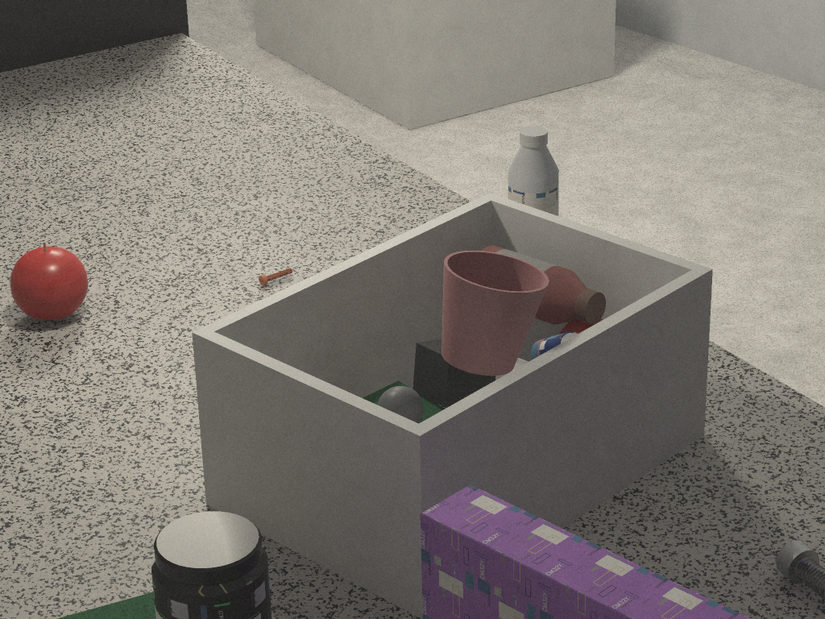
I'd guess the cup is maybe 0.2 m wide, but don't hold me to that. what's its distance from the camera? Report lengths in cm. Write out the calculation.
Physical size ≈ 7.8 cm
Opposite edges: (442, 311), (535, 315)
Size in pixels = sqrt((535 - 442)^2 + (315 - 311)^2) = 93 px
Focal length ≈ 1990 px
Depth = focal length * physical size / size in pixels = 1990 * 7.8 / 93 = 166.9 cm
